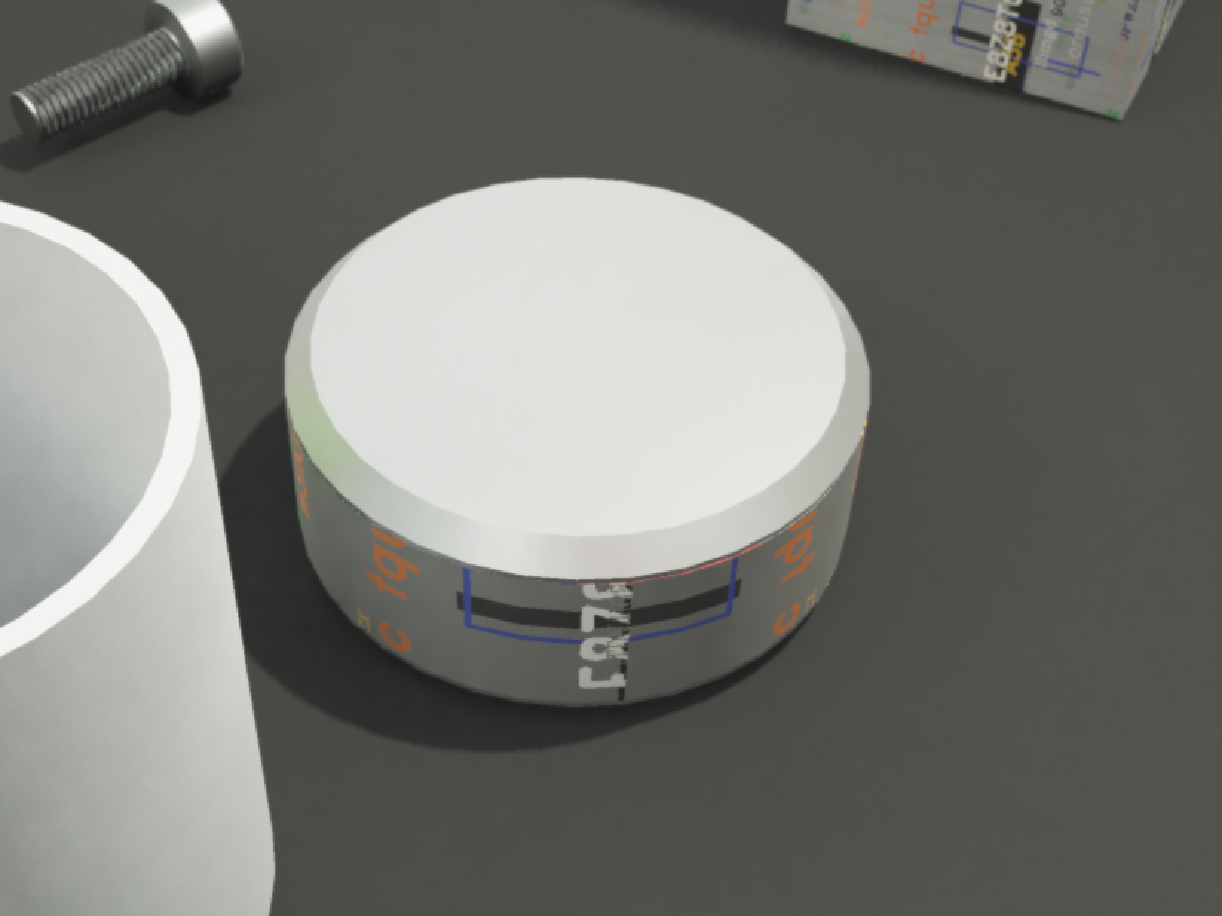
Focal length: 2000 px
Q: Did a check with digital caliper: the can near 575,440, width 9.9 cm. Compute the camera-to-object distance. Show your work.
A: True size: about 9.9 cm (given)
Edge pixels: (291, 442), (861, 442)
Apparent size = 861 - 291 = 570 px
Depth = focal length * true size / apparent size = 2000 * 9.9 / 570 = 34.7 cm
